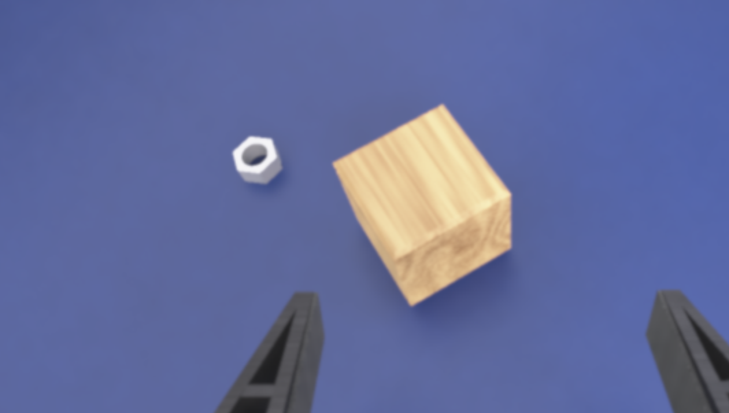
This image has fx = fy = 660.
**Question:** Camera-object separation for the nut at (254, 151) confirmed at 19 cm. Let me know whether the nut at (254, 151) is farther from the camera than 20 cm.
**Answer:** No.

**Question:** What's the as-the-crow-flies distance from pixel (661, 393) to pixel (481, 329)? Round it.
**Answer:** 4 cm.

